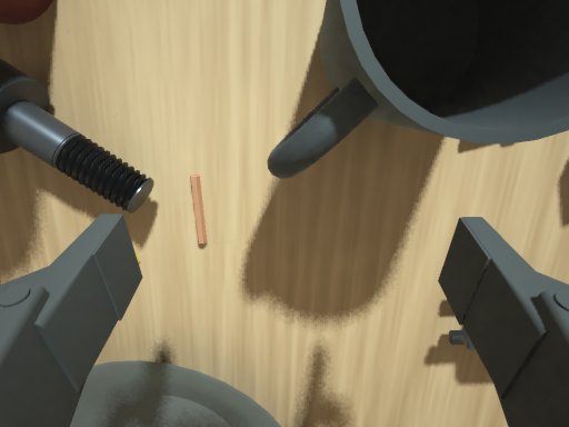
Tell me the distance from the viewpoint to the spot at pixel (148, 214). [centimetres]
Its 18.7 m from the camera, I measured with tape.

Roughly 18.7cm. The 18.7 m figure must have the wrong number or unit.

